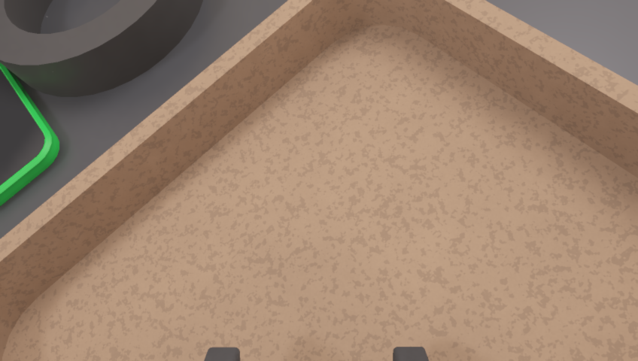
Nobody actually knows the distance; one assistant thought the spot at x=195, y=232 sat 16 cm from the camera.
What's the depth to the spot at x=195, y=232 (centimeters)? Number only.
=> 18
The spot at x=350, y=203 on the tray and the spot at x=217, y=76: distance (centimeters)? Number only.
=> 7
